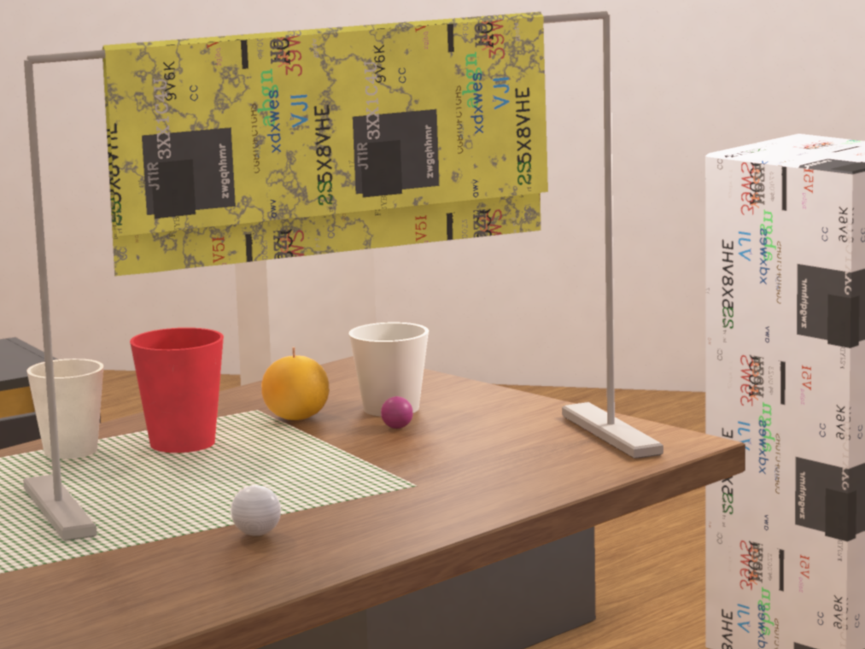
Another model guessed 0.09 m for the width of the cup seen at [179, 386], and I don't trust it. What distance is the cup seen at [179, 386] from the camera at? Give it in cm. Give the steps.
Actual size ~ 7.4 cm
Edges: (140, 392), (219, 388)
Size in the image = sqrt((219 - 140)**2 + (392 - 388)**2) = 79 px
Focal length ~ 2380 px
Depth = focal length * actual size / size in the image = 2380 * 7.4 / 79 = 222.9 cm
